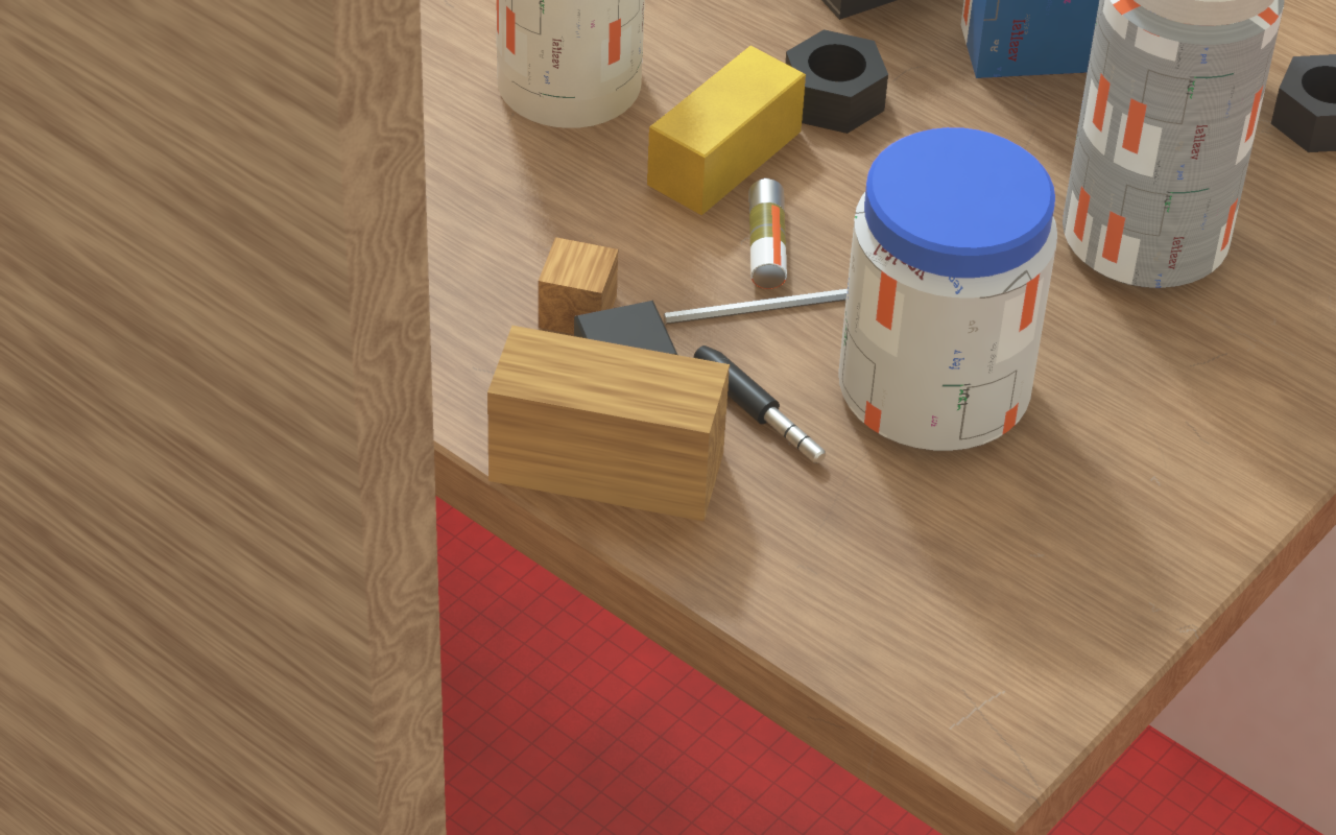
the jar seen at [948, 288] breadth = 72 millimeters
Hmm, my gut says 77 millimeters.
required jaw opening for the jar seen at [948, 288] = 72 millimeters
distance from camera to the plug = 1183 millimeters
